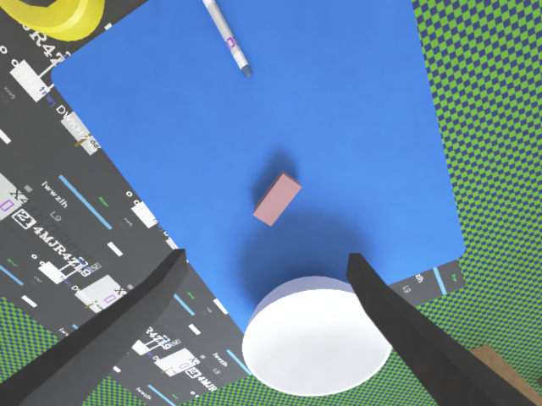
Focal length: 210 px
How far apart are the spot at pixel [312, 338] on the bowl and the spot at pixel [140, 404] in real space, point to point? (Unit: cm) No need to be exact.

~200 centimetres

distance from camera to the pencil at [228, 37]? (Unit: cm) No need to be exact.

~20 centimetres

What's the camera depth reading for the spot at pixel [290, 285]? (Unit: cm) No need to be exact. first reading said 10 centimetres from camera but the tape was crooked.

~25 centimetres

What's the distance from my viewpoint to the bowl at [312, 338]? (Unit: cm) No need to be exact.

~33 centimetres

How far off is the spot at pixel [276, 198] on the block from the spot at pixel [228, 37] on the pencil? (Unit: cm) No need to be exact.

~16 centimetres

